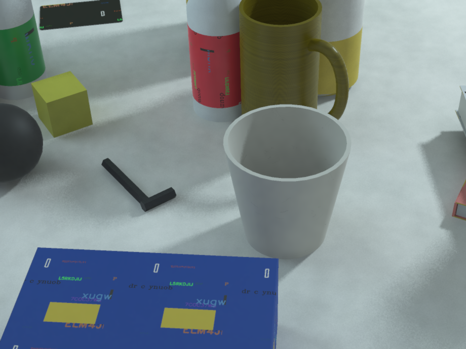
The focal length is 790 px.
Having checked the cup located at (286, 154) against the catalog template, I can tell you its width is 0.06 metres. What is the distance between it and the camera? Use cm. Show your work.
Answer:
Physical size ≈ 6.0 cm (as stated)
Endpoints: (235, 193), (345, 166)
Size in pixels = sqrt((345 - 235)^2 + (193 - 166)^2) = 113 px
Depth = focal length * physical size / size in pixels = 790 * 6.0 / 113 = 41.9 cm
